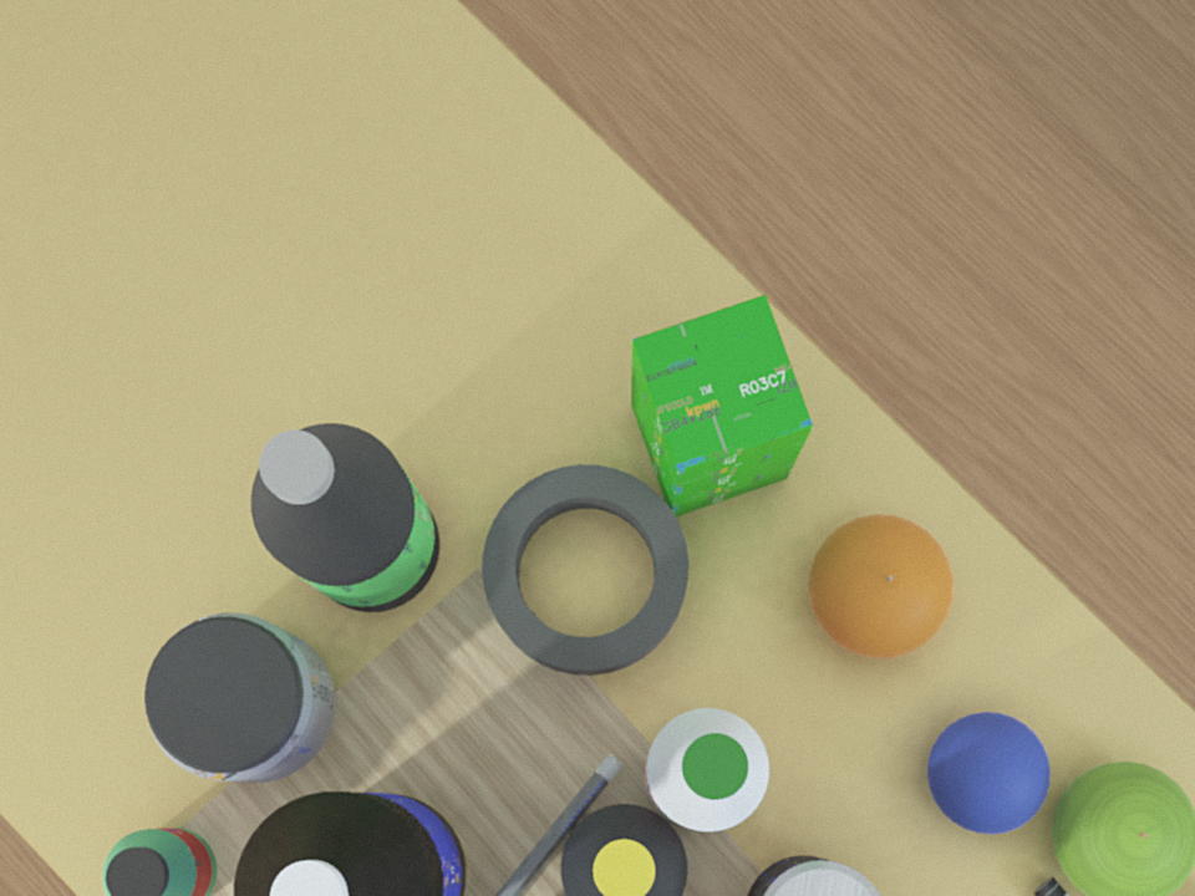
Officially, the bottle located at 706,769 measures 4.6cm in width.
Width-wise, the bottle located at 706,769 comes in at 4.6cm.
